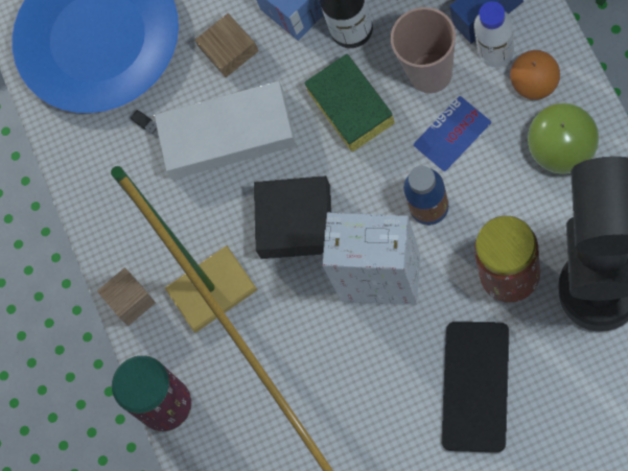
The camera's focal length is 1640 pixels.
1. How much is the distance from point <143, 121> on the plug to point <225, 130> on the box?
0.12 m.
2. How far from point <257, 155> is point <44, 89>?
0.29 m.
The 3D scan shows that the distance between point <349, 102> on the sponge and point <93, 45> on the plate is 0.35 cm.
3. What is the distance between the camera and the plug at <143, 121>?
2.05 m.
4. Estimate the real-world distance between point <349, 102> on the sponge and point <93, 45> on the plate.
I think there's been a mix-up: it looks like 0.35 m, not 0.35 cm.
